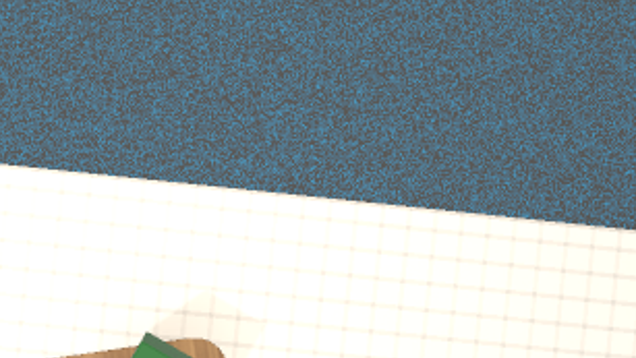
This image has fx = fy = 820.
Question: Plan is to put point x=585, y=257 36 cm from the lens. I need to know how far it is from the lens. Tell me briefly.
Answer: Roughly 43.1 cm from the viewpoint.

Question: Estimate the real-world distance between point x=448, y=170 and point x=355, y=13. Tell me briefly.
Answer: About 25.5 cm, straight-line.

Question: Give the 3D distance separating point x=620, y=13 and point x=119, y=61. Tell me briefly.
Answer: Just about 70.5 cm.

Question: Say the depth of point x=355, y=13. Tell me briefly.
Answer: Estimated at 117.7 cm.

